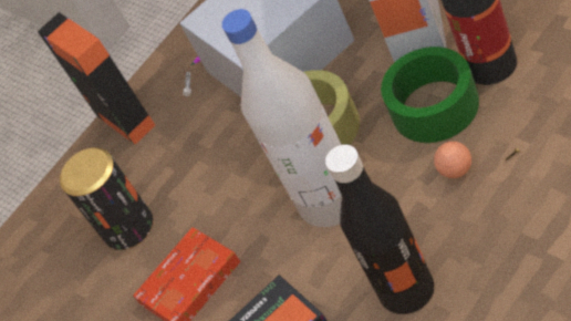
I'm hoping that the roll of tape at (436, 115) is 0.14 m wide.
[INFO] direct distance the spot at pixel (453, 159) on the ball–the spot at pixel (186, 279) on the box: 0.32 m
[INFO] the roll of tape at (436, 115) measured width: 0.1 m
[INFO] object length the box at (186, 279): 0.1 m
